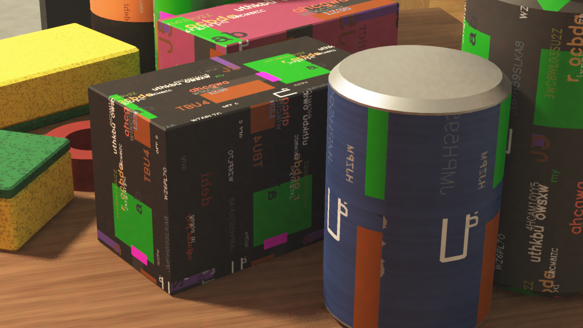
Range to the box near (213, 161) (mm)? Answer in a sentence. Its depth is about 491 mm.
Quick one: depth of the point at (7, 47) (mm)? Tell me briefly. Looks like 712 mm.
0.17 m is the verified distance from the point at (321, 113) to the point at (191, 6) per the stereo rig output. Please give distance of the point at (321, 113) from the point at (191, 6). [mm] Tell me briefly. Using the given value, 170 mm.
